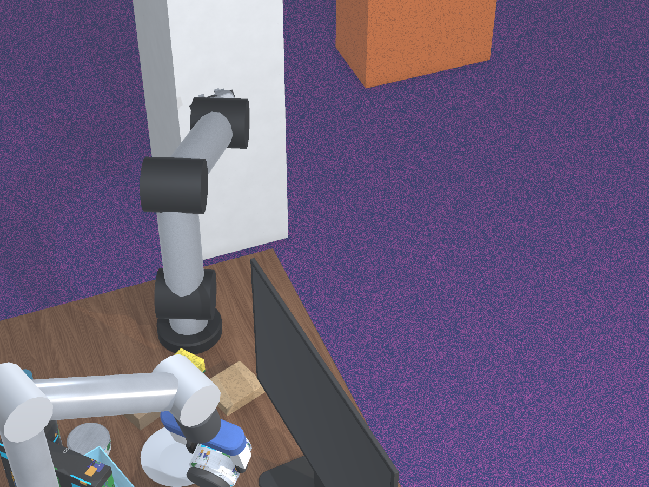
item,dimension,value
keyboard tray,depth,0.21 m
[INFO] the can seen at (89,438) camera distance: 2.34 m
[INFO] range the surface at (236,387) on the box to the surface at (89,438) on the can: 0.32 m
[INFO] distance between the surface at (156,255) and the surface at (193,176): 1.52 m
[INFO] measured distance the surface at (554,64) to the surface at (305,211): 1.28 m
